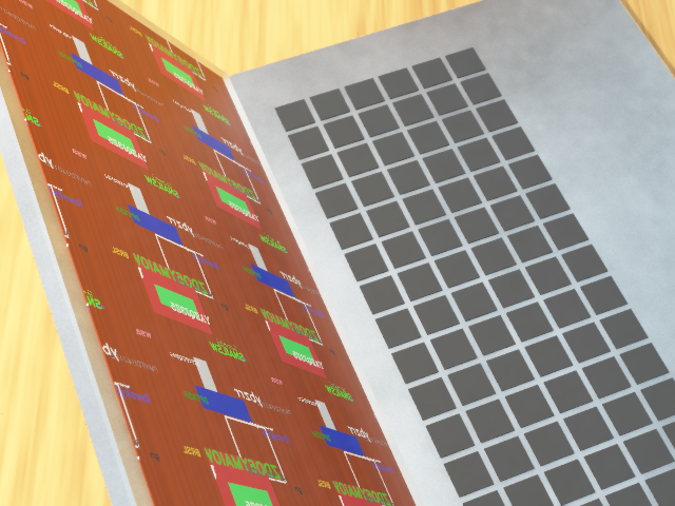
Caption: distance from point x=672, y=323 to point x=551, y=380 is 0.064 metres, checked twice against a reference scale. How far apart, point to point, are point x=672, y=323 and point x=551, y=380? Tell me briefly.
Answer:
Straight-line distance, point x=672, y=323 to point x=551, y=380: 0.064 metres.
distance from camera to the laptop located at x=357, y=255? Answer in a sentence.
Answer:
Seen from the camera, the laptop located at x=357, y=255 lies at a depth of 0.577 metres.
